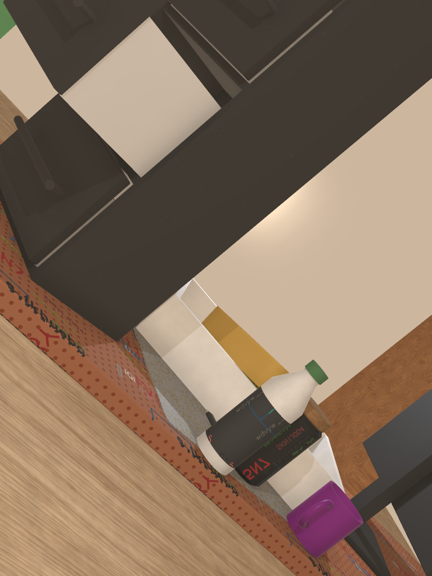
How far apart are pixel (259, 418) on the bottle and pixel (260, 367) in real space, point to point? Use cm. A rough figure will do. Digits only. 21
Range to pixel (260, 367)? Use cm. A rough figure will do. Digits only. 117
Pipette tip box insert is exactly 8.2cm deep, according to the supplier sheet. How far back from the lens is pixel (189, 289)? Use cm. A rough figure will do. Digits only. 138
